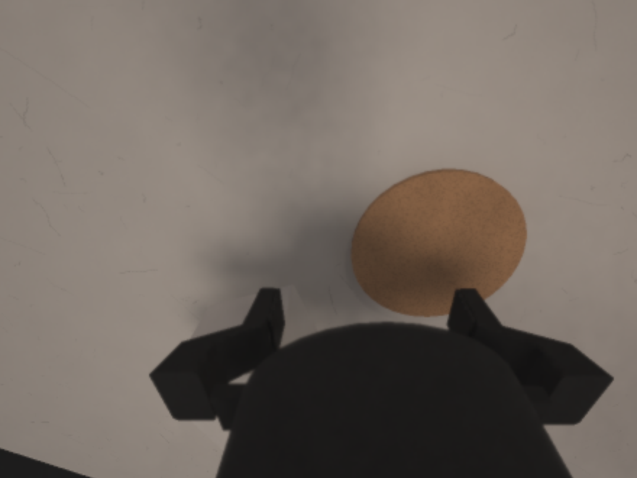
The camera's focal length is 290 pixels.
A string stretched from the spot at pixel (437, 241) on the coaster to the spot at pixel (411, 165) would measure 0.04 m.
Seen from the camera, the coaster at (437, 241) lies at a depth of 0.15 m.
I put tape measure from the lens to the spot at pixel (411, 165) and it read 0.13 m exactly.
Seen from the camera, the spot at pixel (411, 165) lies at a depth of 0.13 m.
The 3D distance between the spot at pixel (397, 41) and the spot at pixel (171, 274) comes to 0.16 m.
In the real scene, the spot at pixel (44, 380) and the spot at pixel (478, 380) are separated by 0.32 m, point to point.
